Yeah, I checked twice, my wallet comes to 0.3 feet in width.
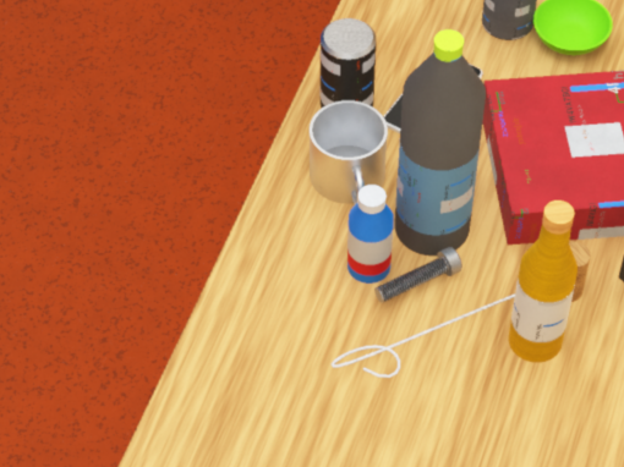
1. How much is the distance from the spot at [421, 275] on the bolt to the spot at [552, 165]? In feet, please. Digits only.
0.7
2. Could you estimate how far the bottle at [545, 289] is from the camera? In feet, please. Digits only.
5.9
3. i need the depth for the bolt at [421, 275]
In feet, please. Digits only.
6.4
